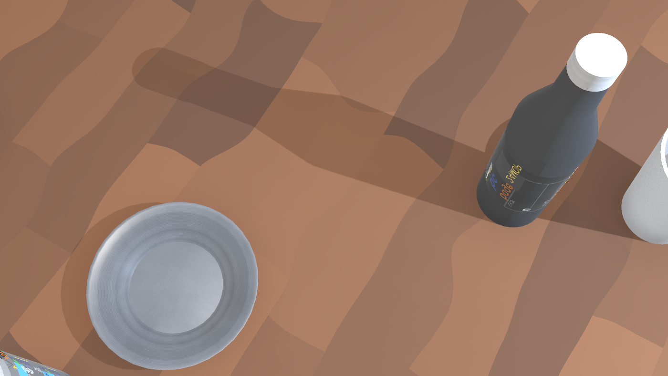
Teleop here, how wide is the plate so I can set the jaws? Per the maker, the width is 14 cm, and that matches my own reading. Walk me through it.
Actual span ~ 14.0 cm (as stated)
There's nothing to calculate: the width is 14.0 cm.
